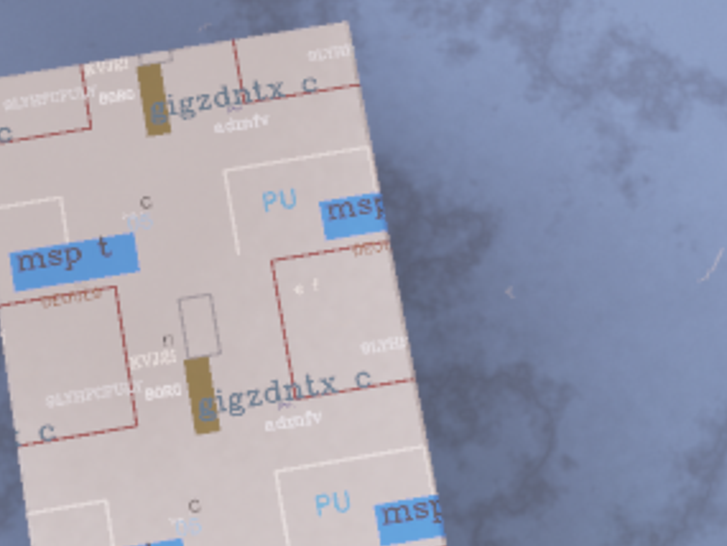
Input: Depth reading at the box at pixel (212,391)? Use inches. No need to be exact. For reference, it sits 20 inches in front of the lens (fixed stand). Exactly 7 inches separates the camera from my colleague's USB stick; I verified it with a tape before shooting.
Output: 20 inches
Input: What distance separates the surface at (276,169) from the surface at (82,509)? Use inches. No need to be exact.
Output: 3 inches
